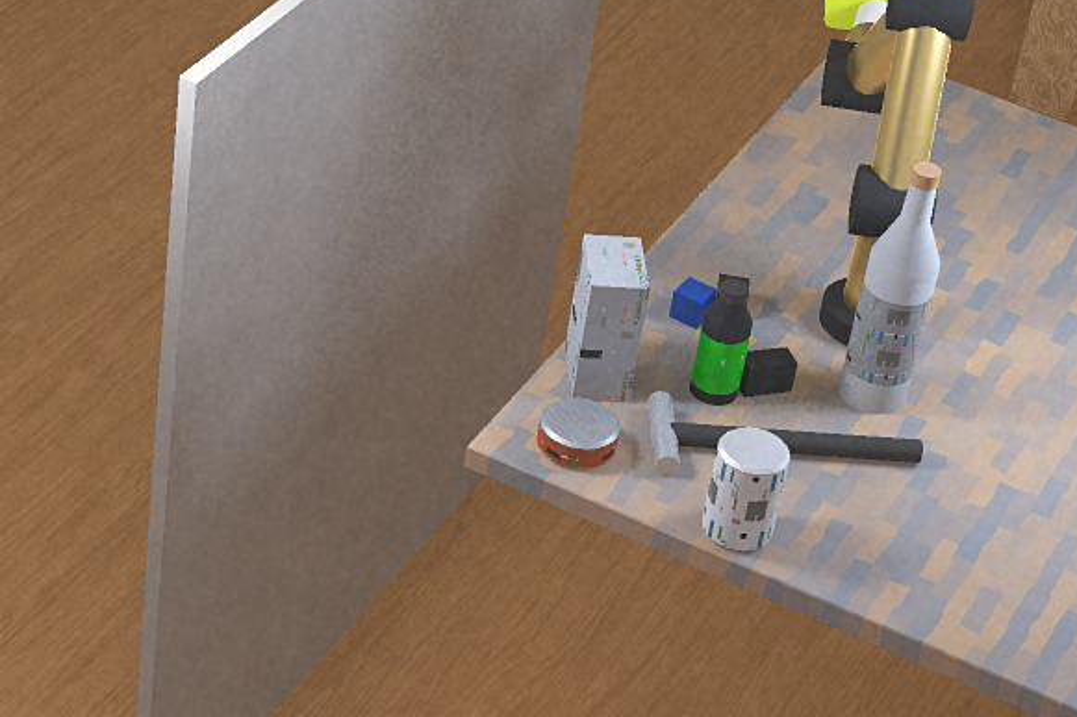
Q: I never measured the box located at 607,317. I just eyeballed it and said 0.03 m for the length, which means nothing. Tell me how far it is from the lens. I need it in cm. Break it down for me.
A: True size ≈ 17.7 cm
Endpoints: (593, 399), (620, 238)
Size in pixels = √((620 - 593)² + (399 - 238)²) = 163 px
Focal length ≈ 2960 px
Depth = focal length · true size / size in pixels = 2960 · 17.7 / 163 = 321.4 cm
